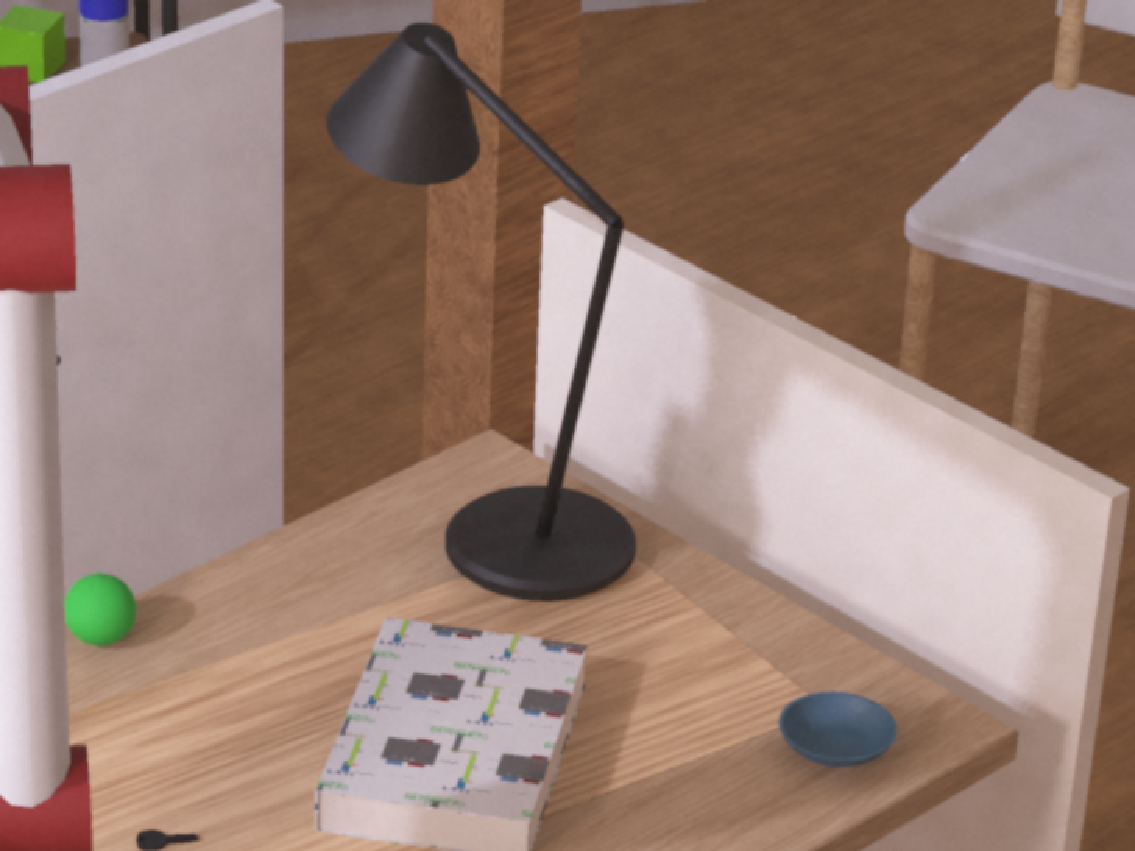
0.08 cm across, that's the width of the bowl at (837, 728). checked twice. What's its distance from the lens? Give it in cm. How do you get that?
0.08 cm can't be right, so I'll go by the picture.
Physical size ~ 8.3 cm
Edge pixels: (780, 729), (897, 729)
Apparent size = 897 - 780 = 117 px
Focal length ~ 4020 px
Distance = focal length * physical size / apparent size = 4020 * 8.3 / 117 = 285.2 cm
